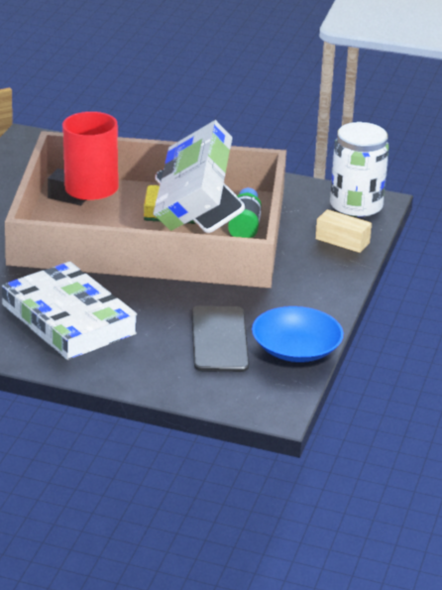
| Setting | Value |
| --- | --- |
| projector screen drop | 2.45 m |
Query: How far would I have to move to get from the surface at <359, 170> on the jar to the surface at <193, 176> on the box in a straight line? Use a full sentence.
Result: The 3D distance between the surface at <359, 170> on the jar and the surface at <193, 176> on the box comes to 0.29 m.
